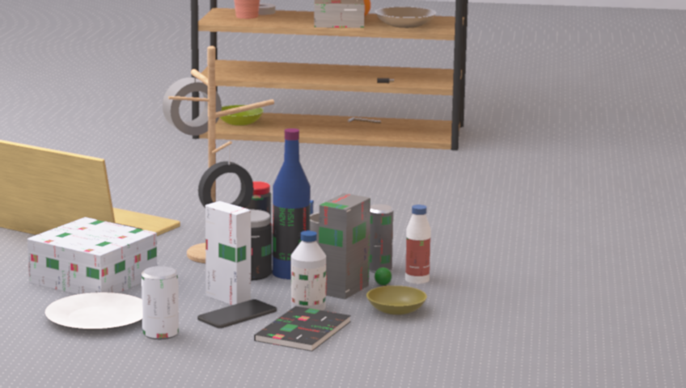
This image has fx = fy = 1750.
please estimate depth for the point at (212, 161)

Approx. 360 centimeters

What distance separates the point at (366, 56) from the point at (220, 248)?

Approx. 238 centimeters

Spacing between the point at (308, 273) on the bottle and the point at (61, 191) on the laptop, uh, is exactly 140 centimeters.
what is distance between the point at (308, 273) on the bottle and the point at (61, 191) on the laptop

140 centimeters

